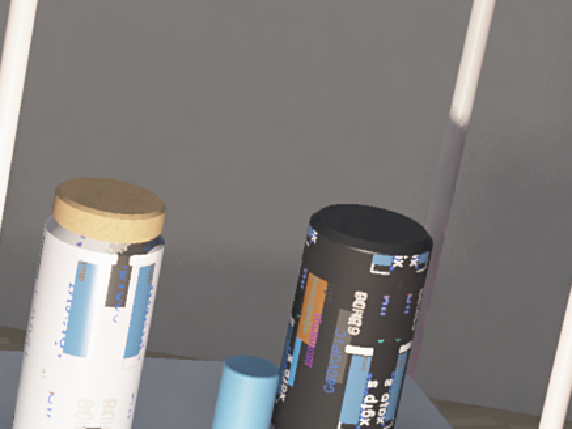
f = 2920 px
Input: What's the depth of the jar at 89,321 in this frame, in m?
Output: 1.4 m
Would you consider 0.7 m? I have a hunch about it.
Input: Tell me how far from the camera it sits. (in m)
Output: 1.4 m
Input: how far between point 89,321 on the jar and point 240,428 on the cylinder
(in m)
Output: 0.1 m
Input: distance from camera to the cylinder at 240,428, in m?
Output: 1.5 m
